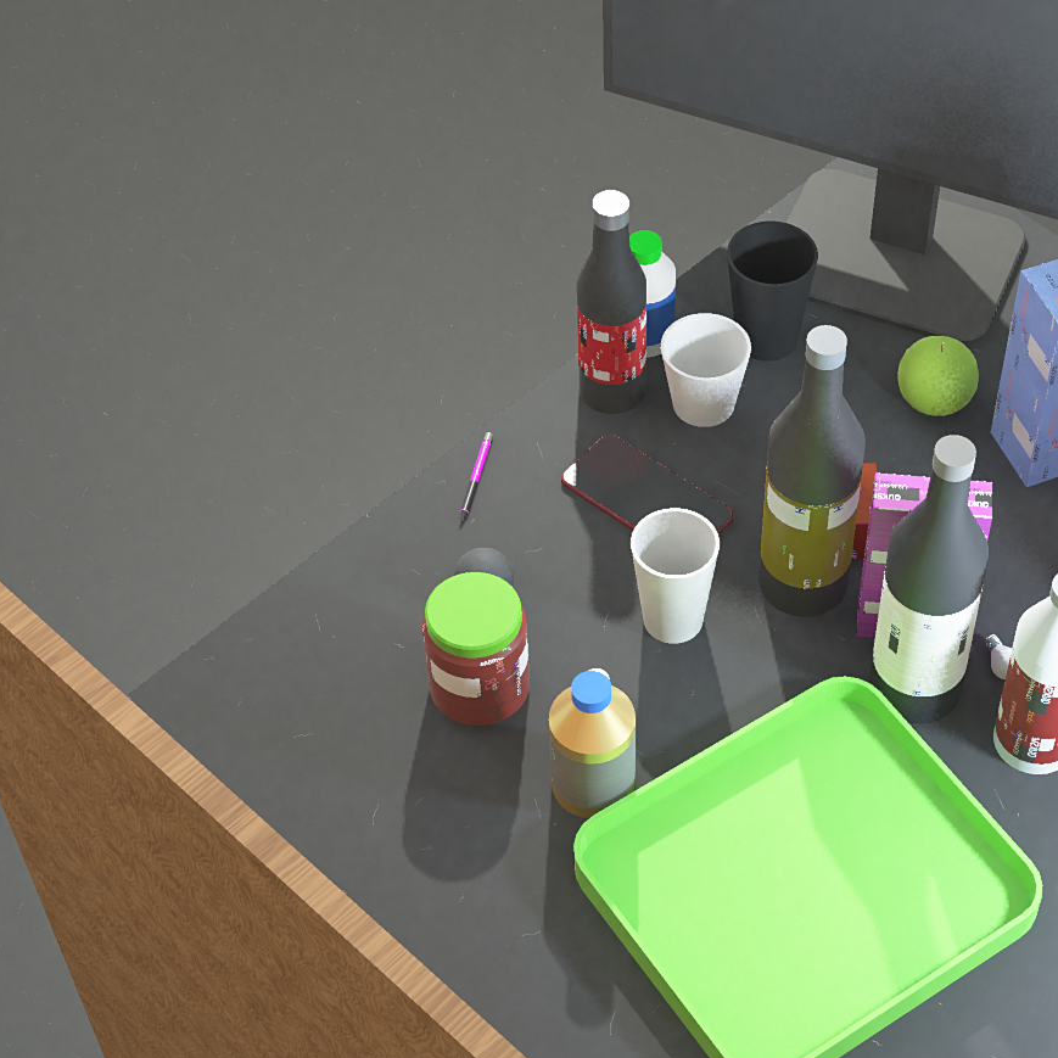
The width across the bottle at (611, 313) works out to 6 cm.
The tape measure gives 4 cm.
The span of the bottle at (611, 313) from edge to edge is 4 cm.
